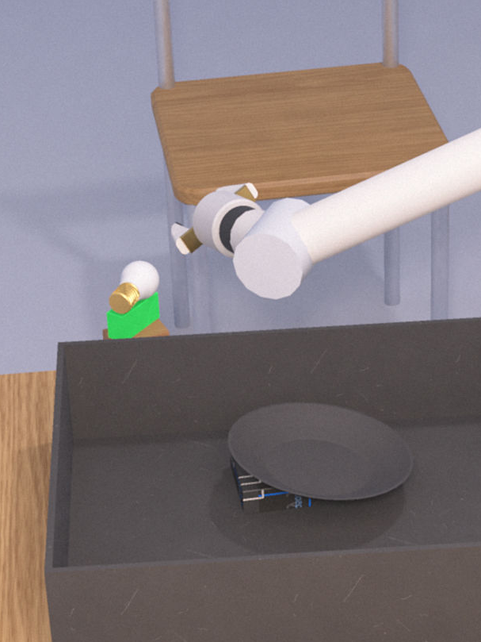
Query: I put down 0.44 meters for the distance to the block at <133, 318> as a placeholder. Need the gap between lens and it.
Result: Approx. 2.24 meters
